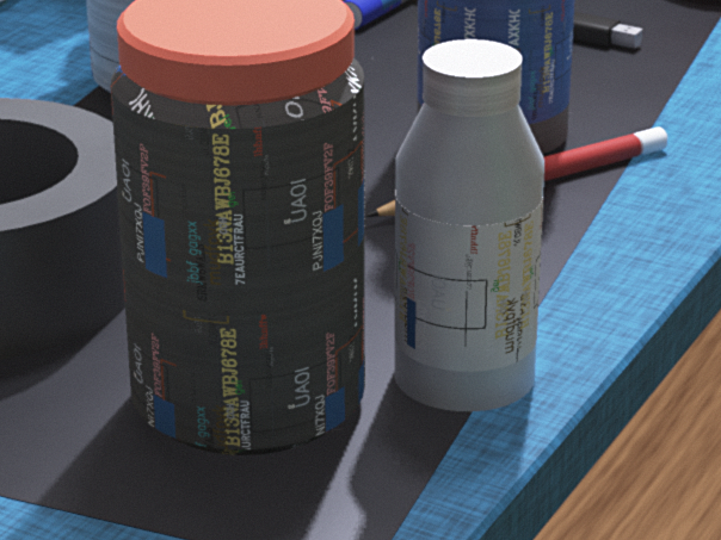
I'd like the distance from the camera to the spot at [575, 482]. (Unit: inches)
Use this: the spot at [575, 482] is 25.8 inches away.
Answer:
It's 25.8 inches.
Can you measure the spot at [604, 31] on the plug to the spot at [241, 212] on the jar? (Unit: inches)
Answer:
Straight line: 15.1 inches.
